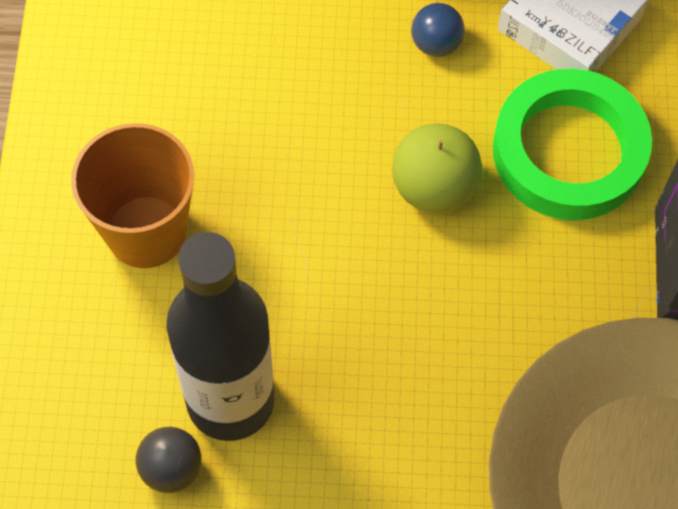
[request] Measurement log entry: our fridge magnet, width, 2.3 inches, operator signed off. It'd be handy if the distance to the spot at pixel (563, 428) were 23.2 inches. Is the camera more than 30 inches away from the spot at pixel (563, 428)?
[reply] Yes.
